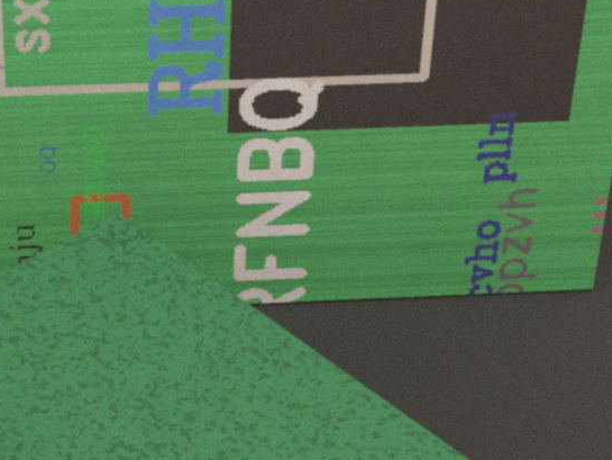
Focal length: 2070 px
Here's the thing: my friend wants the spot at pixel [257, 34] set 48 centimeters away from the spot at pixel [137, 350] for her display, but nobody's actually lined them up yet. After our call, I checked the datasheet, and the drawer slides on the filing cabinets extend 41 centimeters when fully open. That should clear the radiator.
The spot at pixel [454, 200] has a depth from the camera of 42 centimeters.
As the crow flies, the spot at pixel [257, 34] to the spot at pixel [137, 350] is 7 centimeters.
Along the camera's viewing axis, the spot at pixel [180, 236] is 42 centimeters out.
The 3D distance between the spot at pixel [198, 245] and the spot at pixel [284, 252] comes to 2 centimeters.
